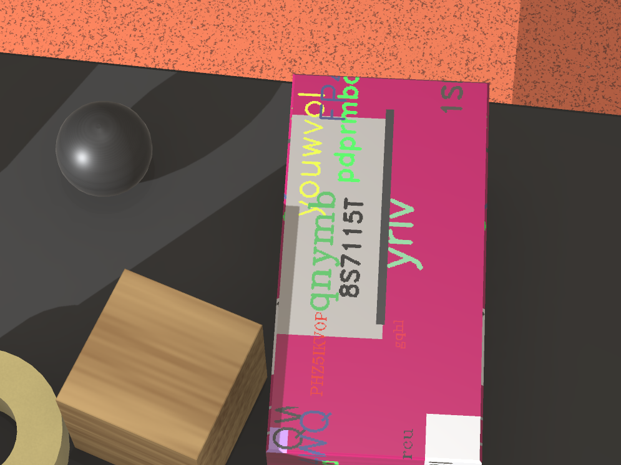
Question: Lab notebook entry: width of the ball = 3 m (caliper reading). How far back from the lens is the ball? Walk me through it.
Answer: 3 m can't be right, so I'll go by the picture.
Actual span ≈ 3.4 cm
Edges: (57, 157), (150, 140)
Apparent span = √((150 - 57)² + (157 - 140)²) = 95 px
Focal length ≈ 1840 px
Depth = focal length · actual span / apparent span = 1840 · 3.4 / 95 = 65.9 cm
